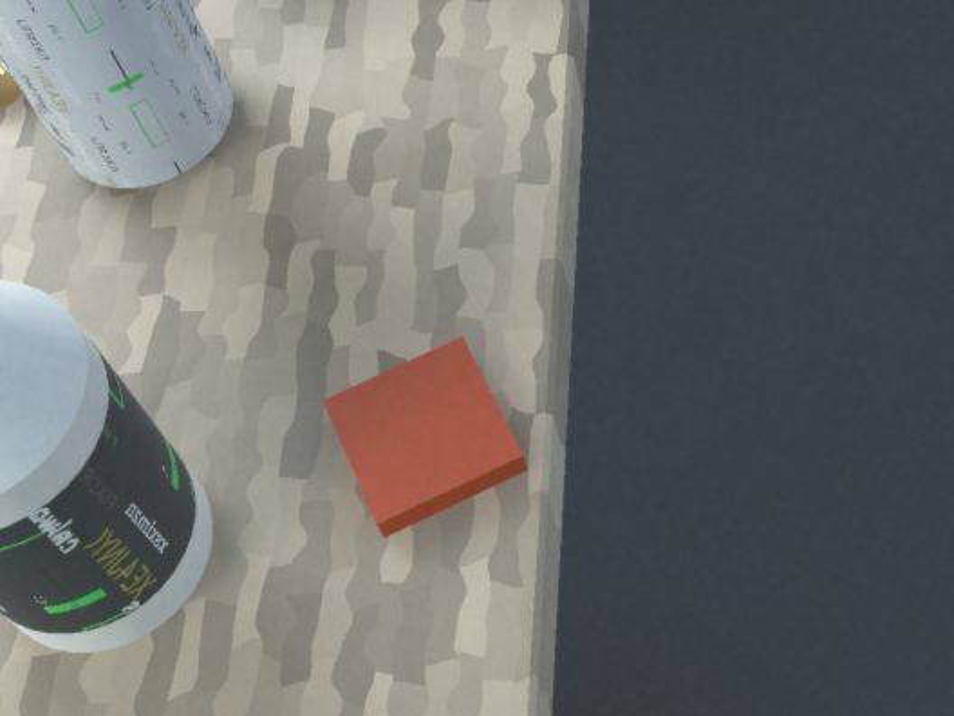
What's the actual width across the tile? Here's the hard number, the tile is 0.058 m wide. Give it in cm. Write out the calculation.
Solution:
Actual size = 5.8 cm (given)
There's nothing to calculate: the width is 5.8 cm.
